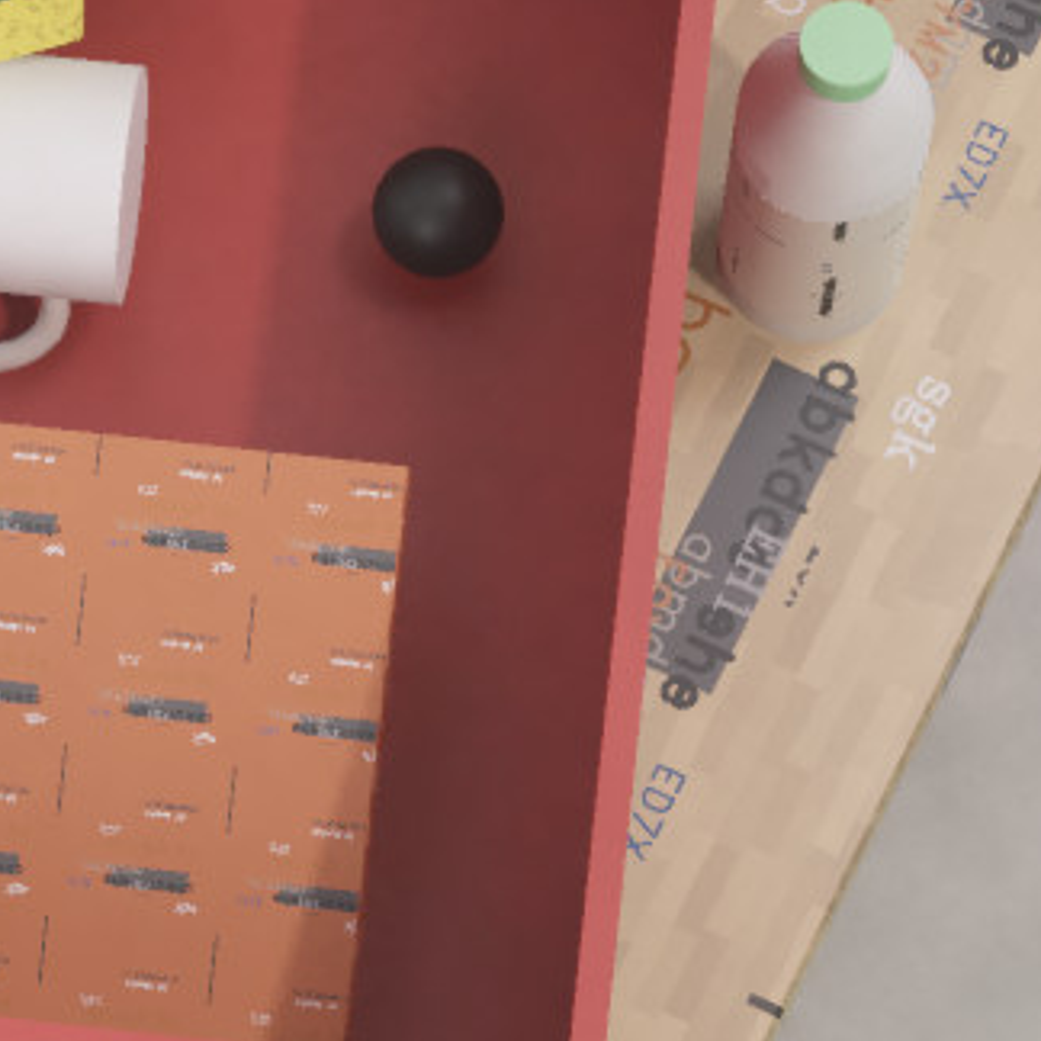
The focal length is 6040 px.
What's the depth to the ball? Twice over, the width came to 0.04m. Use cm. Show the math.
Real span ~ 4.0 cm, as given
Opposite edges: (392, 257), (483, 166)
Span in pixels = sqrt((483 - 392)**2 + (257 - 166)**2) = 129 px
Distance from the camera = focal length * real span / span in pixels = 6040 * 4.0 / 129 = 187.3 cm
